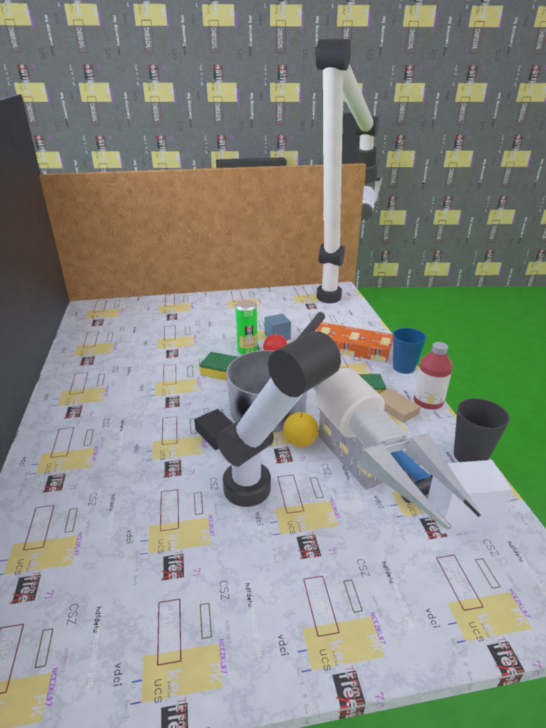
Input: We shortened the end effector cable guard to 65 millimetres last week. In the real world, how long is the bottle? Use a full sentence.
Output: The overall length of the bottle works out to 150 millimetres.
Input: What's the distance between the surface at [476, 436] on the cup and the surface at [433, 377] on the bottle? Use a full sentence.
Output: In the real scene, the surface at [476, 436] on the cup and the surface at [433, 377] on the bottle are separated by 185 millimetres, point to point.
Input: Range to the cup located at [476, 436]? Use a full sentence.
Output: The distance from the camera to the cup located at [476, 436] is 863 millimetres.
